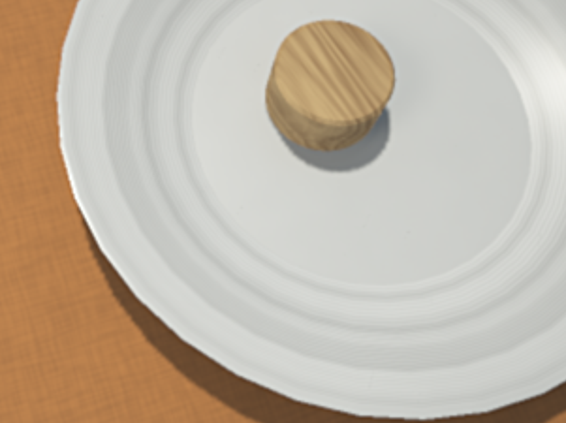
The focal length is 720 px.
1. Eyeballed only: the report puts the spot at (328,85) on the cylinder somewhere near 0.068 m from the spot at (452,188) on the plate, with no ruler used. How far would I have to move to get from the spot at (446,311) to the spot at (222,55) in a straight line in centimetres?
13.4 cm
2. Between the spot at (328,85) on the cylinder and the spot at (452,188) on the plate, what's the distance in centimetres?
6.6 cm
